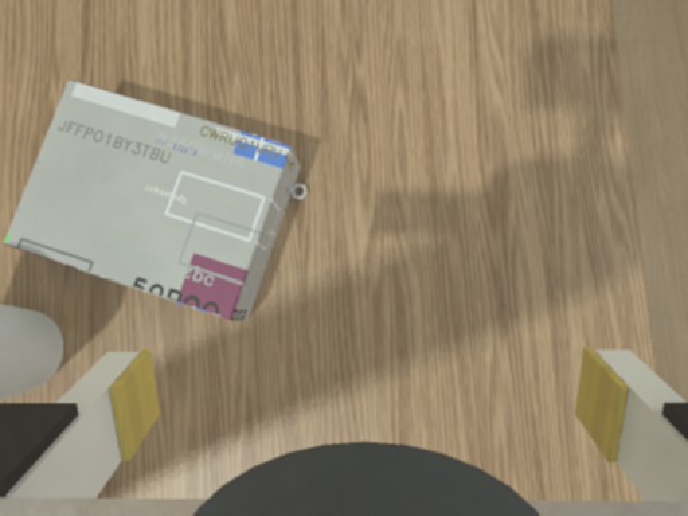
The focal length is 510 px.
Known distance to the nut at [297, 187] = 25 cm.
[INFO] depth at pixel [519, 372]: 24 cm
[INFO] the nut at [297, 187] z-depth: 25 cm
